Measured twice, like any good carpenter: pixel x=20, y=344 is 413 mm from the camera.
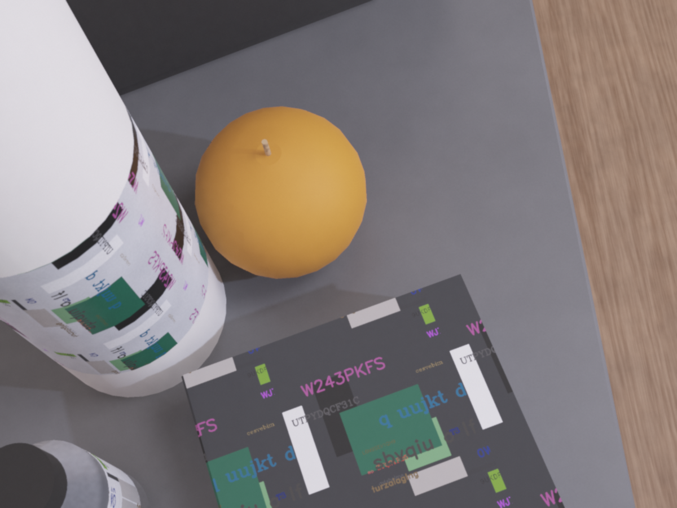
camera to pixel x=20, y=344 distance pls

I'll go with the given 413 mm.

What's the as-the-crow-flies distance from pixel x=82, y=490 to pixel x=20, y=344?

123 mm

